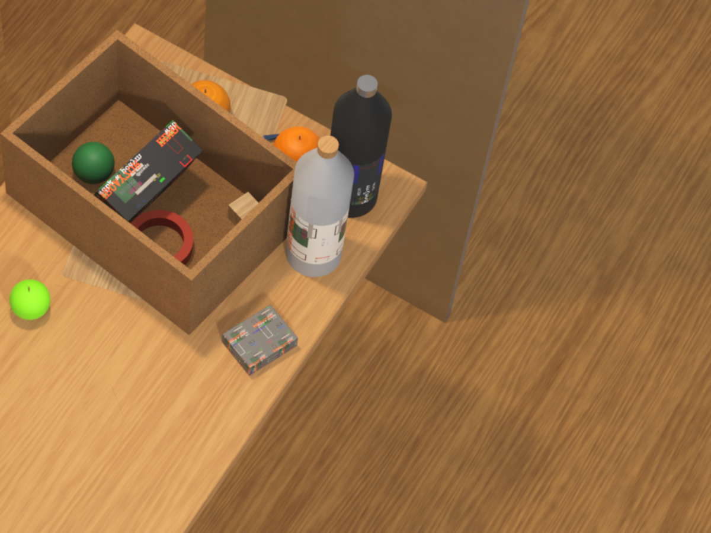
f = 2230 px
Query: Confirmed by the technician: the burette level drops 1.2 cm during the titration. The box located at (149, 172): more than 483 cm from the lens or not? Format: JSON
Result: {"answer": false}
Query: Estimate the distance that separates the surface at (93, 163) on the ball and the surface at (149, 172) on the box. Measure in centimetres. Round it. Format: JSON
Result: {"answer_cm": 11}
